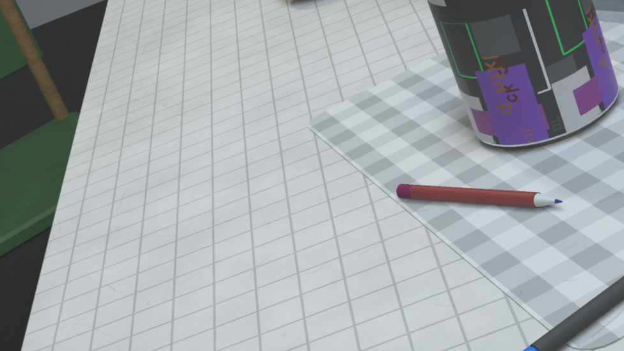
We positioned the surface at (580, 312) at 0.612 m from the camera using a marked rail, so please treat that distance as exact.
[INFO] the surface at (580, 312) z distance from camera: 0.612 m
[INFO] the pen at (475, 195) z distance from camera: 0.758 m
